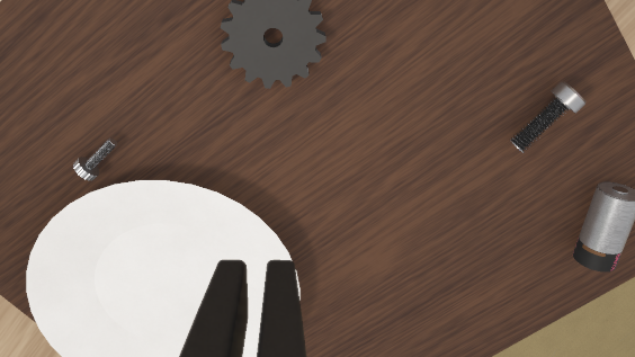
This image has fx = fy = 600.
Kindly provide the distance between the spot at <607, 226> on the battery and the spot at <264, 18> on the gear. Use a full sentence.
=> Measured in 3D, the distance from the spot at <607, 226> on the battery to the spot at <264, 18> on the gear is 23.5 cm.
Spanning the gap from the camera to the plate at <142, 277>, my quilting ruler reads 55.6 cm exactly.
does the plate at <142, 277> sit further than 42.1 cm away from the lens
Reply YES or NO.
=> YES
